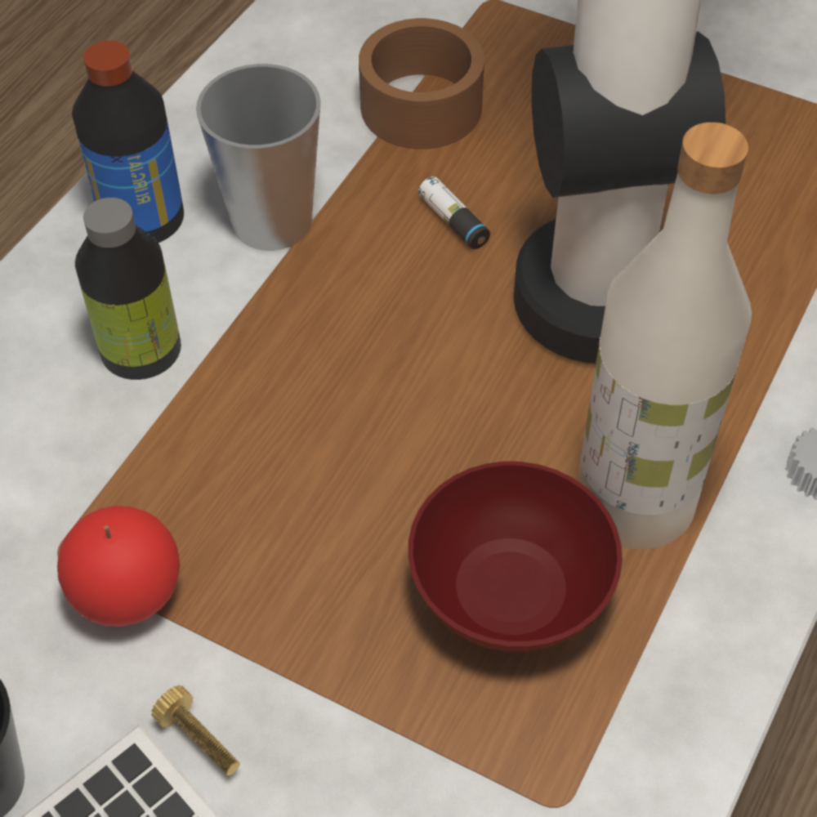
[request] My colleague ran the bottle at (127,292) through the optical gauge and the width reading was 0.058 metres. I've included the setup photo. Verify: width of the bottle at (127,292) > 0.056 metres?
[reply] Yes
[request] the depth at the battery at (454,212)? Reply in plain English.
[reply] Depth: 1.105 metres.
